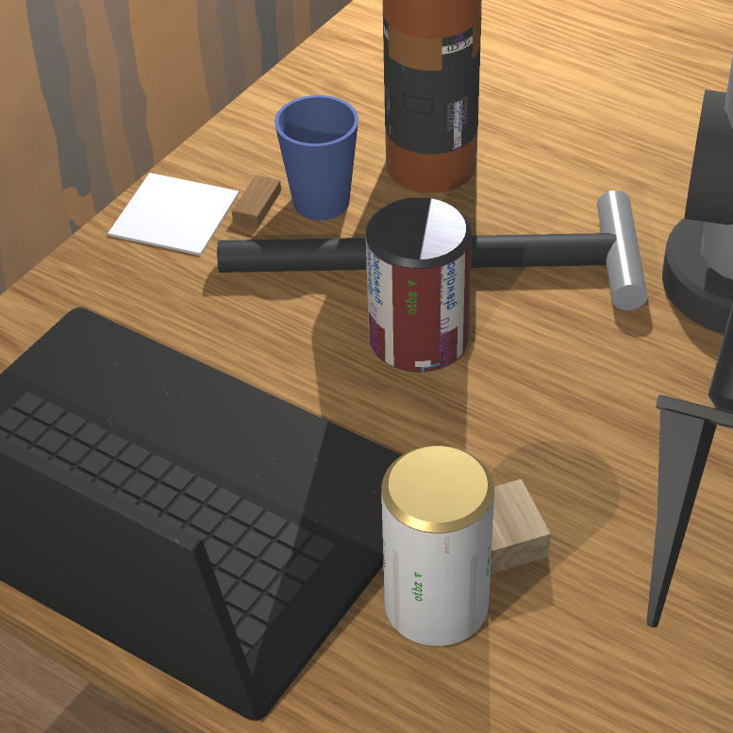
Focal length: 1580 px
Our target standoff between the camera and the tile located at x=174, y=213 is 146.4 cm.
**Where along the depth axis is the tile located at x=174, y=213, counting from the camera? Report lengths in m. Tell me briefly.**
Looks like 1.284 m.

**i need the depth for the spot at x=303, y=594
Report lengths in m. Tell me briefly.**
Somewhere near 1.006 m.

